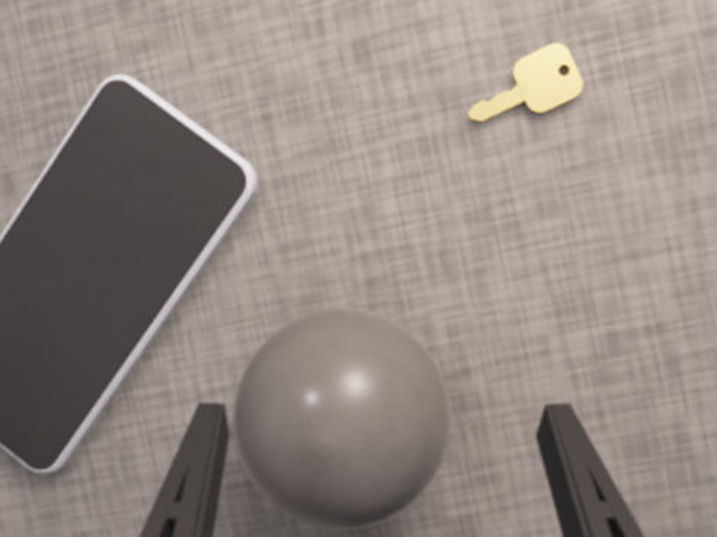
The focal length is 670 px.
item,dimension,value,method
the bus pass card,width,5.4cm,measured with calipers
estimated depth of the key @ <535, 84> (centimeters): 22.5
